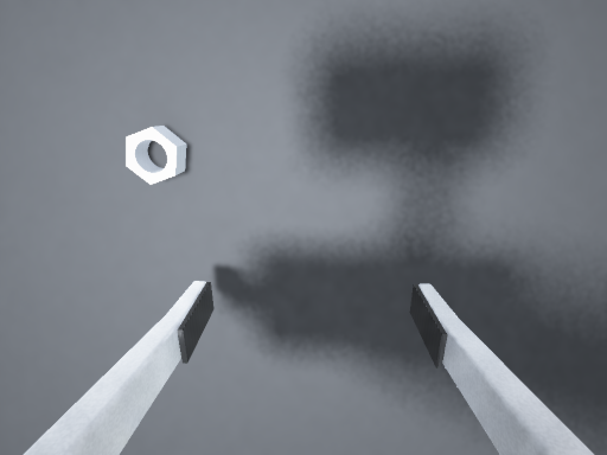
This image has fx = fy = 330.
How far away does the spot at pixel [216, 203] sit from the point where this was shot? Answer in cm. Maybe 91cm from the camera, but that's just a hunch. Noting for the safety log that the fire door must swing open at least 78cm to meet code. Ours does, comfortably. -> 14.2 cm.
